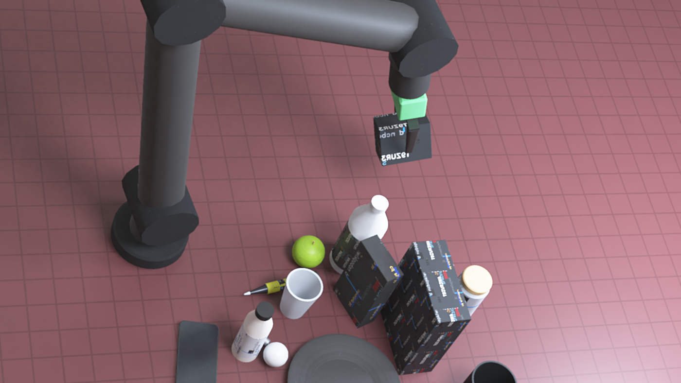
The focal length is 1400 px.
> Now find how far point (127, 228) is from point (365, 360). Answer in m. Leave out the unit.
0.5
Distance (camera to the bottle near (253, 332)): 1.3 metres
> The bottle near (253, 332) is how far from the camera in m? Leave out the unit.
1.3
